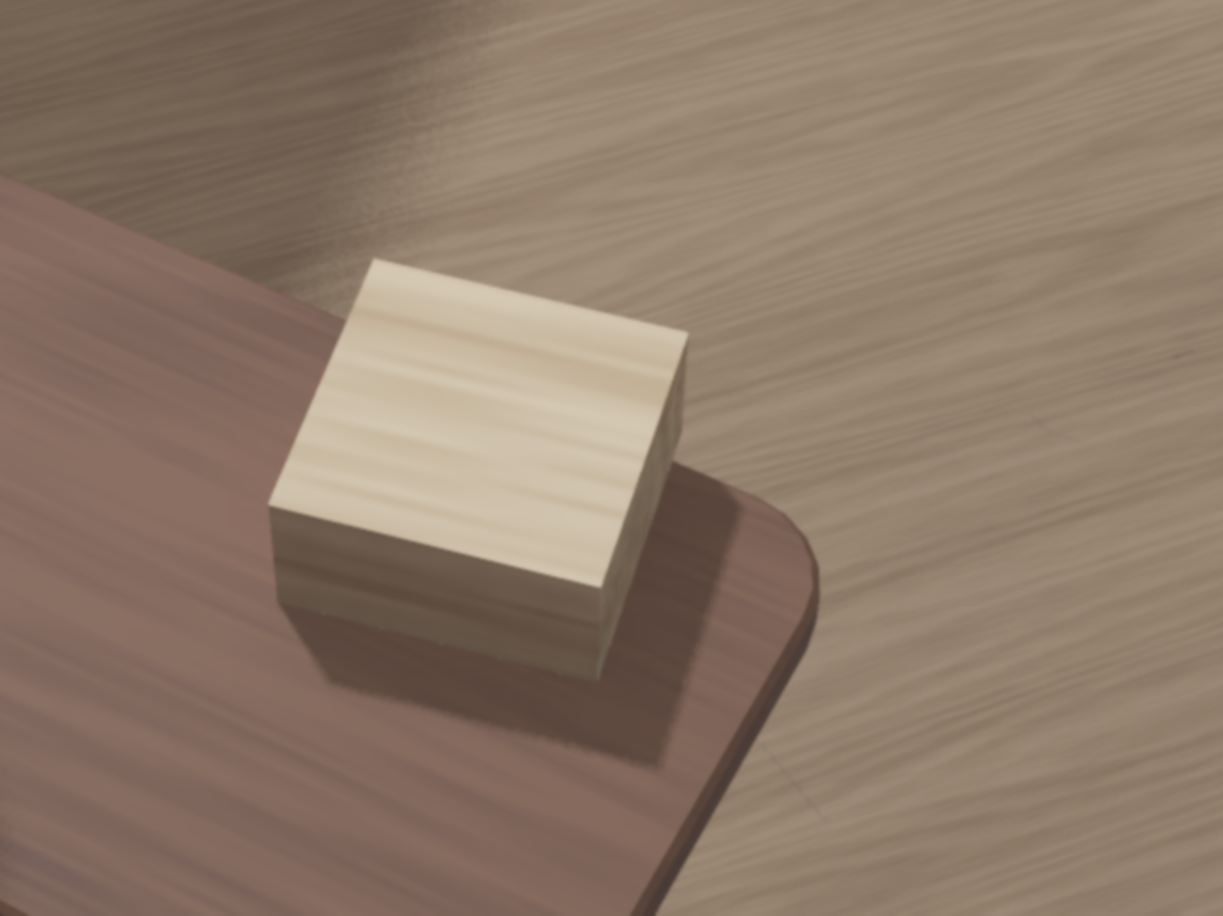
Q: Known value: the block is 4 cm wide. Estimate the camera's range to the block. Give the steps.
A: Actual span ≈ 4.0 cm (given)
Edges: (304, 422), (654, 510)
Span in the image = √((654 − 304)² + (510 − 422)²) = 361 px
Focal length ≈ 3380 px
Depth = focal length × actual span ÷ span in the image = 3380 × 4.0 ÷ 361 = 37.5 cm
